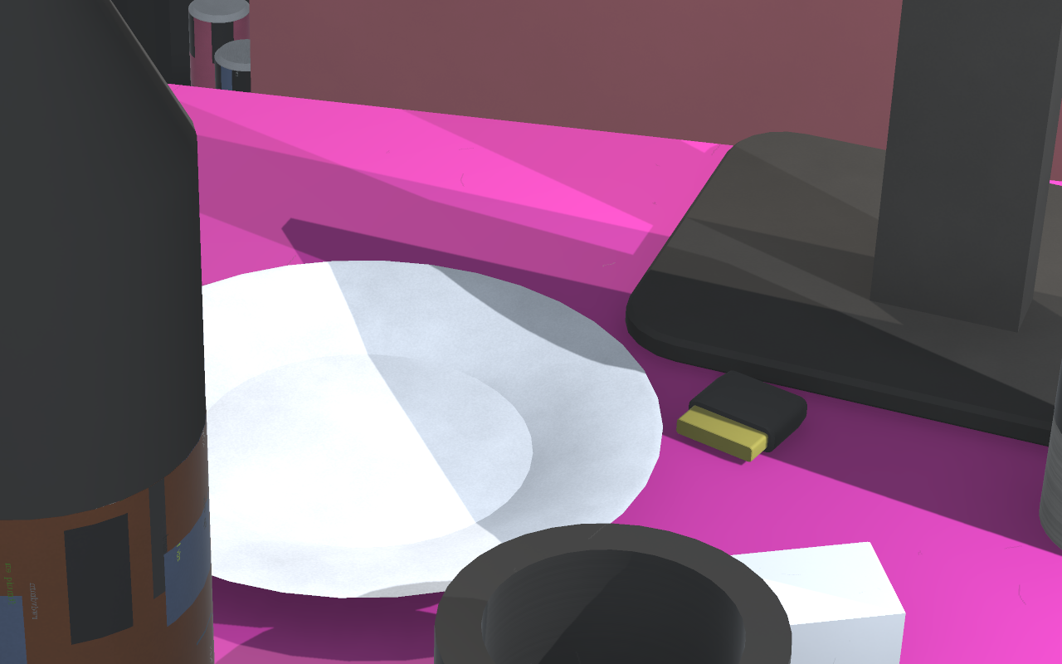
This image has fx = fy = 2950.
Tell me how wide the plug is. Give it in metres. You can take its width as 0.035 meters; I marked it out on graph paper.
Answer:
0.035 meters
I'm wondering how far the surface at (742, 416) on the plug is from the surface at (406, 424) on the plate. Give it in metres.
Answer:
~0.114 meters
